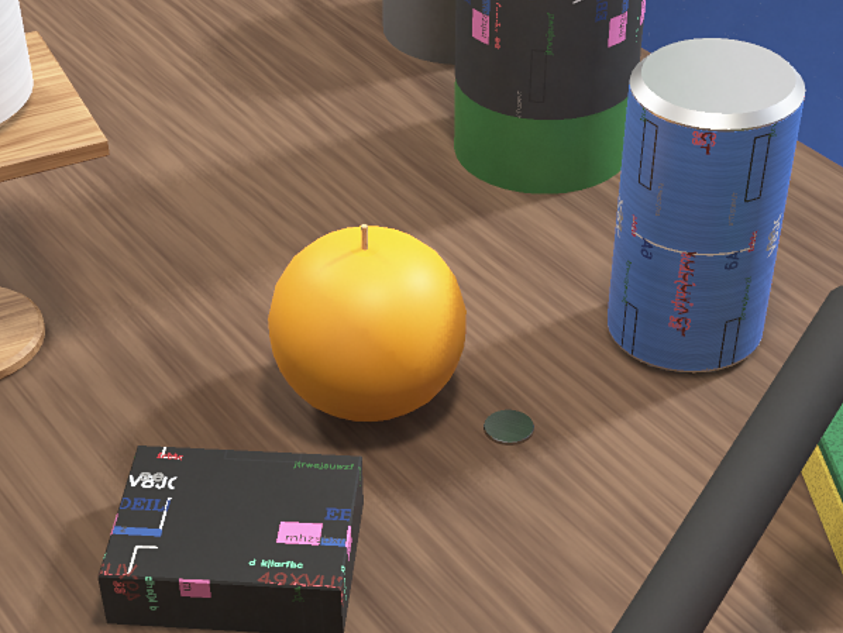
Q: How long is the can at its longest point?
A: ~0.133 m
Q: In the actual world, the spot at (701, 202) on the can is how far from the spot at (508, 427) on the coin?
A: ~0.116 m
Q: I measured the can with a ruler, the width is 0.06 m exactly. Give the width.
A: 0.06 m
